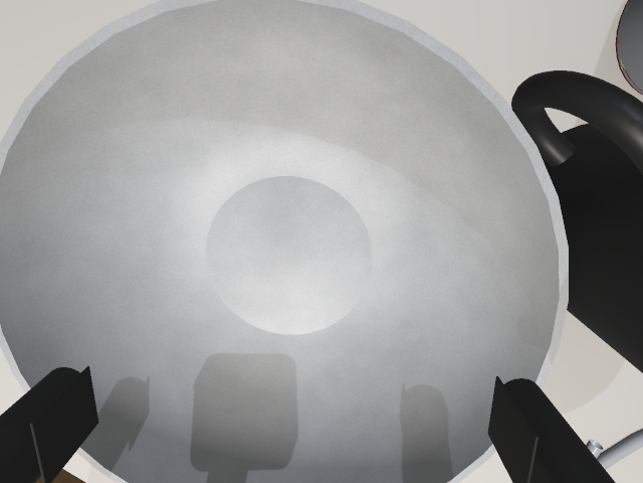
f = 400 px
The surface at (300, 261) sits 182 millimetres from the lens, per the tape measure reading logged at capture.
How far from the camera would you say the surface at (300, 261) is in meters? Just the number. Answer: 0.182
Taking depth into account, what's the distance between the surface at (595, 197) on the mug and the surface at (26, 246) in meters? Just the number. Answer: 0.185
